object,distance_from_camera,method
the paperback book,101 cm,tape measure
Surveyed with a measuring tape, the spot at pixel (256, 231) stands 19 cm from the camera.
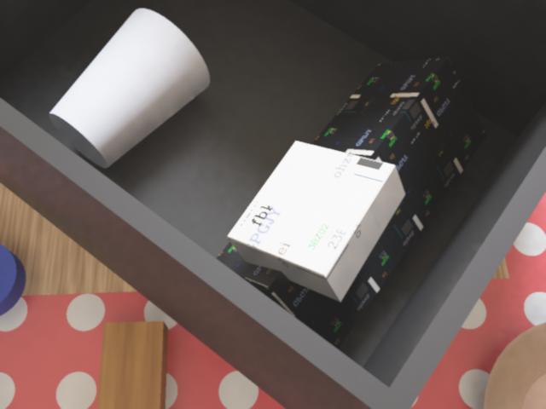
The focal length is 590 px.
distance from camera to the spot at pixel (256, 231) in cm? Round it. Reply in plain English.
In camera coordinates, the spot at pixel (256, 231) has a depth of 19 cm.
